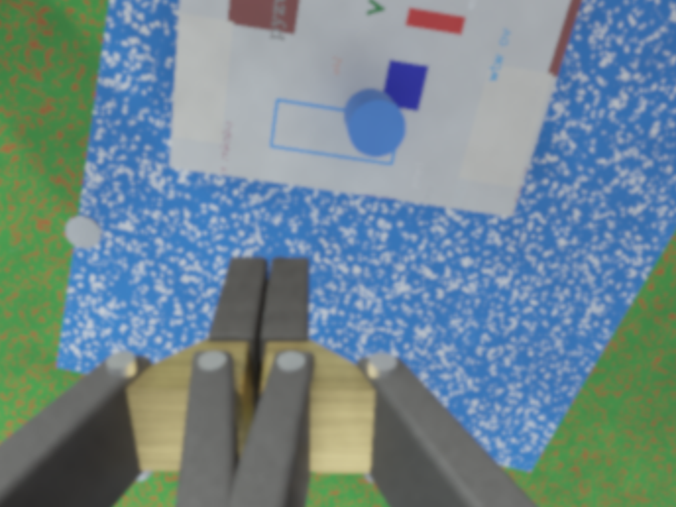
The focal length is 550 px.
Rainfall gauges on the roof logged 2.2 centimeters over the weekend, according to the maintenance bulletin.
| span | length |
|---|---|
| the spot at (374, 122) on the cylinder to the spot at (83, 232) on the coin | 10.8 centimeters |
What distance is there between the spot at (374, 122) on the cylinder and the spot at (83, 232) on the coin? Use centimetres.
10.8
